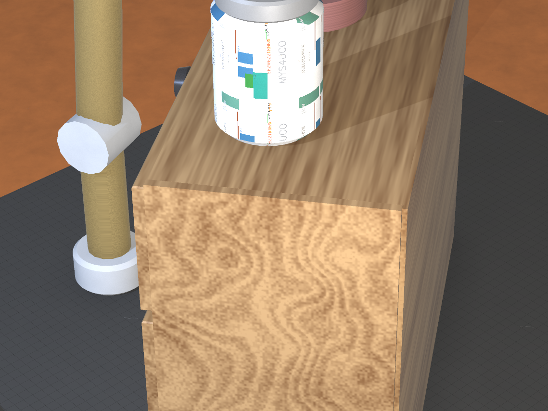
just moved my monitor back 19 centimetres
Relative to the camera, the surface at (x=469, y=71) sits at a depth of 316.9 centimetres.
